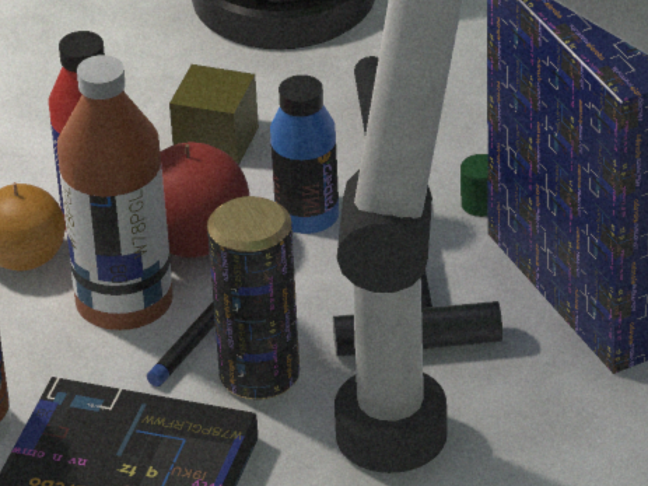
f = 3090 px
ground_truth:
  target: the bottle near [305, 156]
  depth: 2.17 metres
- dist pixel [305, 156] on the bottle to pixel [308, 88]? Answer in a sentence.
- It comes to 0.05 metres.
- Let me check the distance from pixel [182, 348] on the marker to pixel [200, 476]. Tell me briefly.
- 0.14 metres
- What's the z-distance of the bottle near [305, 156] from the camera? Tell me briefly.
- Based on your figure, 2.17 metres.
